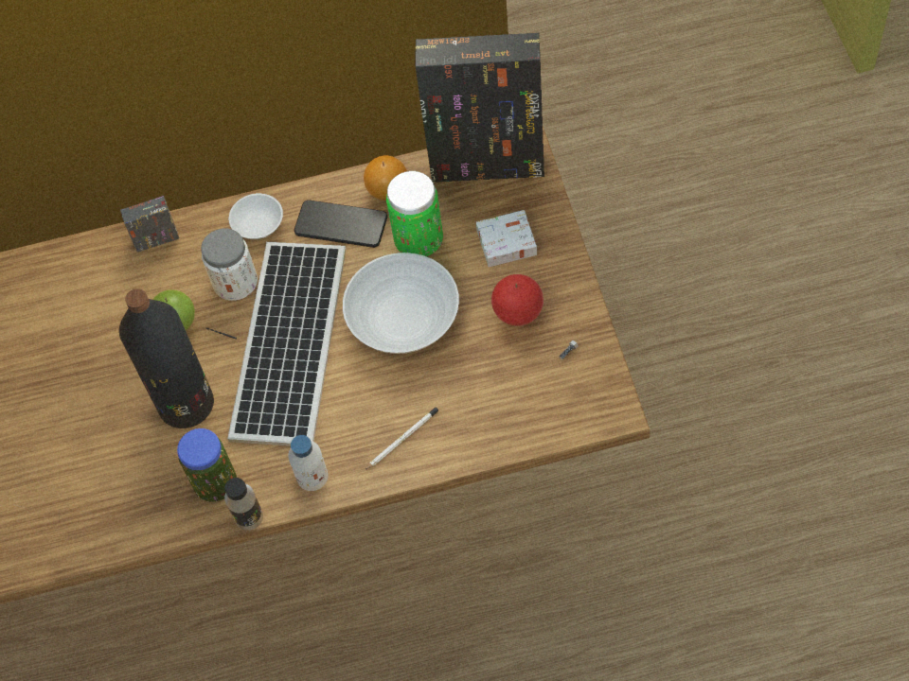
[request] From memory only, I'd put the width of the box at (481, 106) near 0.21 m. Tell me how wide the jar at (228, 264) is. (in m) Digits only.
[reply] 0.07
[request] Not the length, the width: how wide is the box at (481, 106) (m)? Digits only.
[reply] 0.18
